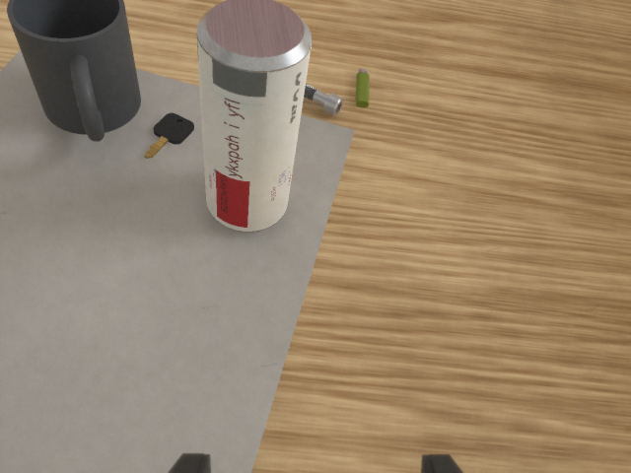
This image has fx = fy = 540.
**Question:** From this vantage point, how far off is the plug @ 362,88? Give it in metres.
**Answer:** about 0.426 m

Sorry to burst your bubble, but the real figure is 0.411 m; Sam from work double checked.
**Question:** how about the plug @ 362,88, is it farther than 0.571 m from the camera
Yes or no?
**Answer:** no

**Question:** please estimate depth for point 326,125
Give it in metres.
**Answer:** about 0.392 m

